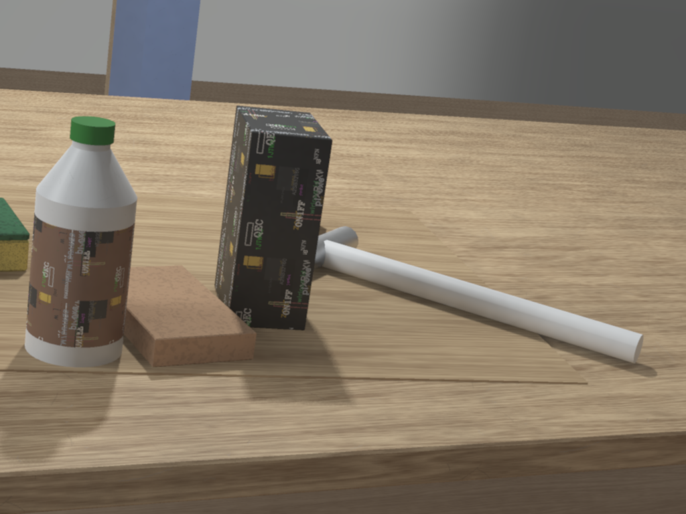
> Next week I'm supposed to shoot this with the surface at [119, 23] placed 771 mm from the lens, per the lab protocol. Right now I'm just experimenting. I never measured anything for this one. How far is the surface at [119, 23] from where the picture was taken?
around 3540 mm
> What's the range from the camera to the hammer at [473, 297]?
around 1089 mm
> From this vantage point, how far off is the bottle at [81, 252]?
around 851 mm
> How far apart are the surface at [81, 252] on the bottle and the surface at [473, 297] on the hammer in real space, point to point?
around 378 mm
